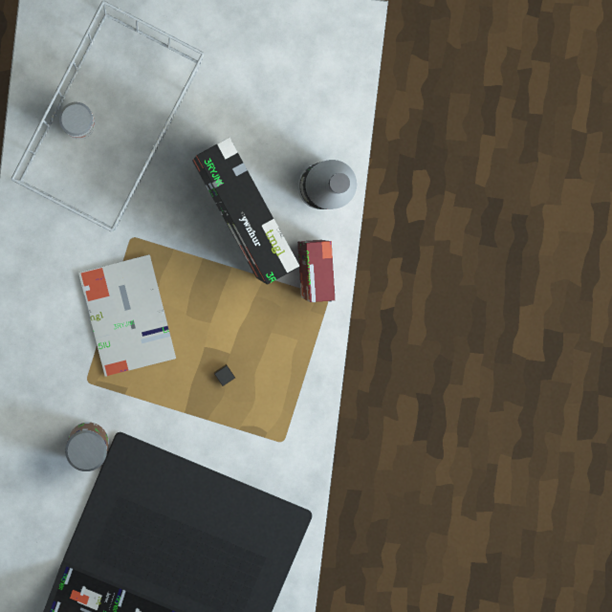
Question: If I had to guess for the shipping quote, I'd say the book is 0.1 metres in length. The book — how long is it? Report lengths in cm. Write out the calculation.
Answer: Distance from the camera ≈ 300.4 cm
Opposite edges: (114, 264), (140, 366)
Size in the image = √((140 - 114)² + (366 - 264)²) = 105 px
Focal length ≈ 1840 px
Real size = distance from the camera · size in the image / focal length = 300.4 · 105 / 1840 = 17.1 cm
